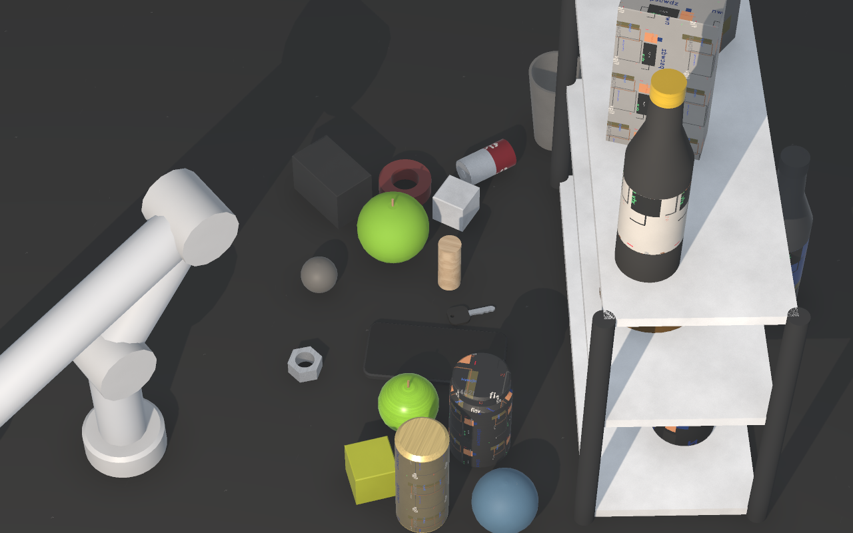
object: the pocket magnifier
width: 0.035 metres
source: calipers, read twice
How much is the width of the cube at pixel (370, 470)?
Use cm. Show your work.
Distance ≈ 221.5 cm
Endpoints: (348, 475), (394, 464)
Size in pixels = √((394 − 348)² + (475 − 464)²) = 47 px
Focal length ≈ 2220 px
True size = distance × size in pixels / focal length = 221.5 × 47 / 2220 = 4.7 cm
